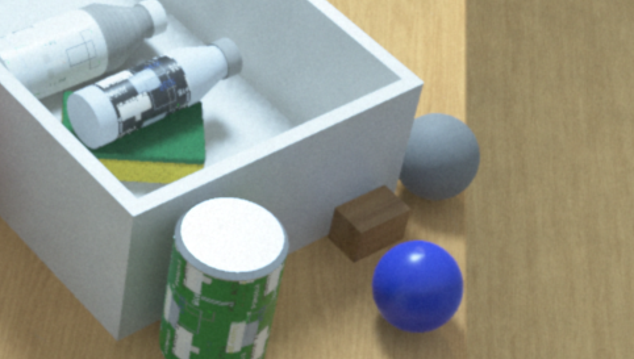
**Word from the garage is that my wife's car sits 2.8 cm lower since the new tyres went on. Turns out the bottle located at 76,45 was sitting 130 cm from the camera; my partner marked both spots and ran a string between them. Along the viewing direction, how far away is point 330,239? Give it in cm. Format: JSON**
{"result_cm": 126.3}

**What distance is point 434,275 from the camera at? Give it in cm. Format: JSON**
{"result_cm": 117}

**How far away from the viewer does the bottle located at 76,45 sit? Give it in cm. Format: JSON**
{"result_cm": 130}

